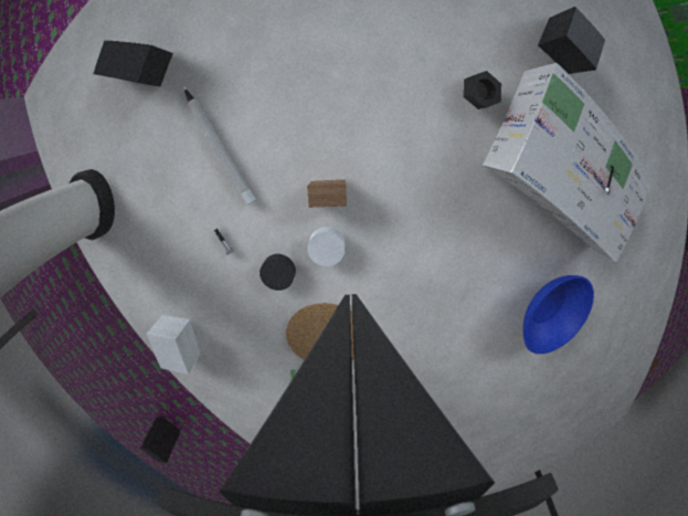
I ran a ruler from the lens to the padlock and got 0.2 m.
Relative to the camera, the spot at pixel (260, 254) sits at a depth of 0.283 m.
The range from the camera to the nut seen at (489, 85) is 0.201 m.
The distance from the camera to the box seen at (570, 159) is 0.182 m.
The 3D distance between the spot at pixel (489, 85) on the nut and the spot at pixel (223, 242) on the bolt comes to 0.304 m.
